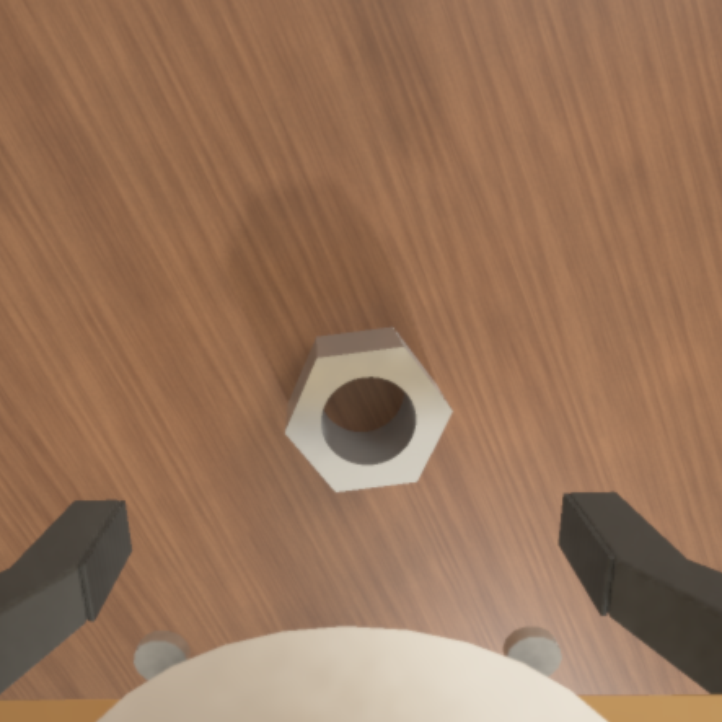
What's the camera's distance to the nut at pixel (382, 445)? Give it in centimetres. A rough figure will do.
About 13 cm

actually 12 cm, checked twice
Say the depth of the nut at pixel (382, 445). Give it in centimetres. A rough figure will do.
12 cm

